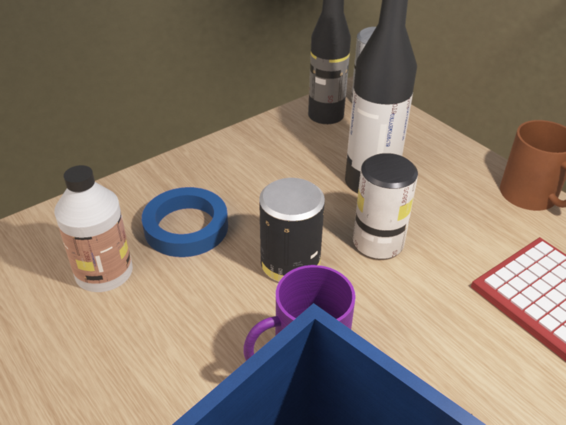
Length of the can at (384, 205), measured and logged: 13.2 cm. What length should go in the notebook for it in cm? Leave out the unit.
13.2
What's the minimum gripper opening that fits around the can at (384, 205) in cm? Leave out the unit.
6.3
